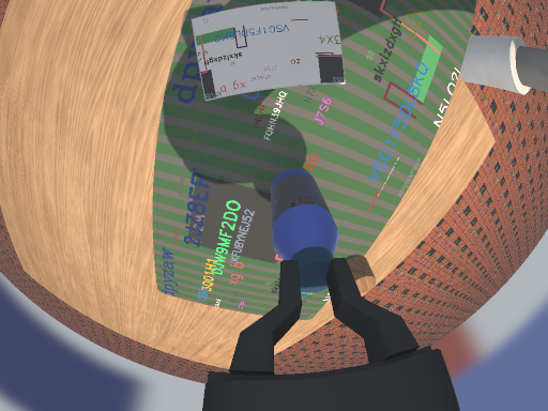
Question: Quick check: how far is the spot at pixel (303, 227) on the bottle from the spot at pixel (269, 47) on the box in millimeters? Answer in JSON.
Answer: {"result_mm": 112}

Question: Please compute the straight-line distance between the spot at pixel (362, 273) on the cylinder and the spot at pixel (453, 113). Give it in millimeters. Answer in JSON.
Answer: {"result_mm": 232}

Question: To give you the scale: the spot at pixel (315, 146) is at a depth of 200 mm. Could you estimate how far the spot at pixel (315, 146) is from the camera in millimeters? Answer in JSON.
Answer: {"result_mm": 200}

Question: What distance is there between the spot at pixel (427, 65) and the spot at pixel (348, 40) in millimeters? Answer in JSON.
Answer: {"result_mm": 94}

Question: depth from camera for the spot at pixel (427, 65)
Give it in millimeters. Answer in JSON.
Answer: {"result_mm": 151}

